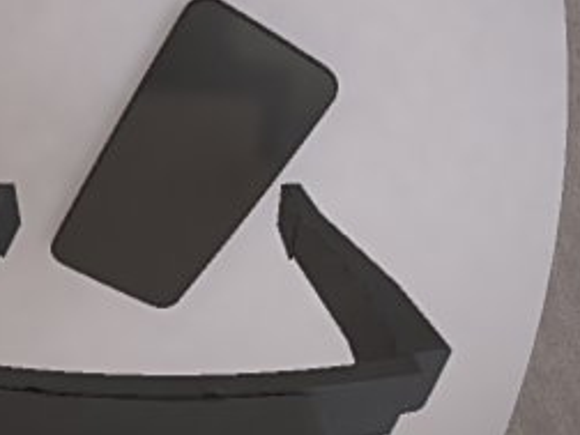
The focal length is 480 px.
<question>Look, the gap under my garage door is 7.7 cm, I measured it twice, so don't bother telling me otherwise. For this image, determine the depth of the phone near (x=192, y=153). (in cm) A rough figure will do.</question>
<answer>Somewhere near 19 cm.</answer>
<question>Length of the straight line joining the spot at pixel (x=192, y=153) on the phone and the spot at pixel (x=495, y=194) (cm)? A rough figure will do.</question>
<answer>Close to 16 cm.</answer>
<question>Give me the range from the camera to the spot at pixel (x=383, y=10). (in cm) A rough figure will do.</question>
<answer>18 cm or so.</answer>
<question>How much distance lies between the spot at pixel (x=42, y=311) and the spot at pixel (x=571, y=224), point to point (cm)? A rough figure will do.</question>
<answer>It comes to 68 cm.</answer>
